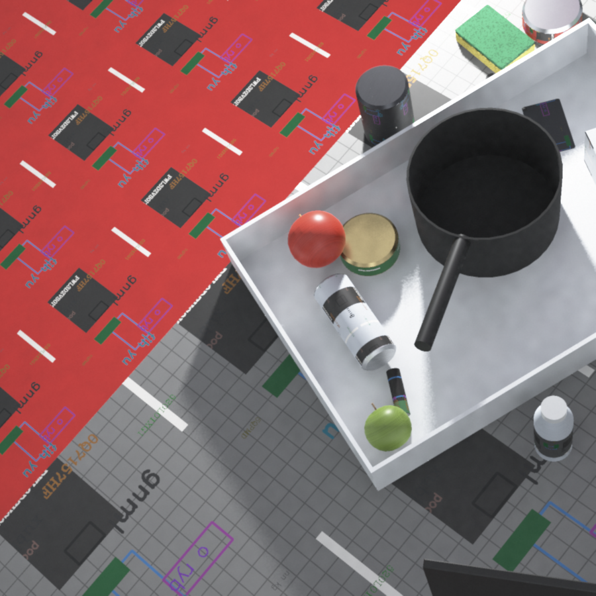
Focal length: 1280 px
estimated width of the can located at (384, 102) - 0.2 feet
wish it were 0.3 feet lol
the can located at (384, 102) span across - 0.2 feet
